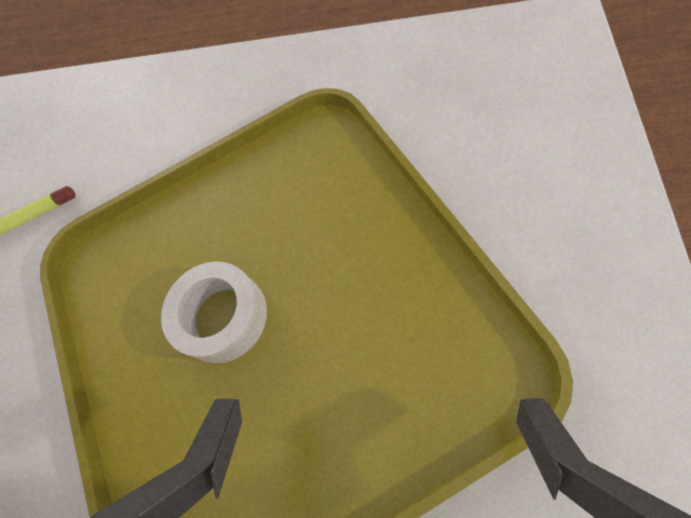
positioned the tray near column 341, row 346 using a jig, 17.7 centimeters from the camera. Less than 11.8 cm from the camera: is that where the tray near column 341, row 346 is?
no
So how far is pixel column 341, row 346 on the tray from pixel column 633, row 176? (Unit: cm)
14.9
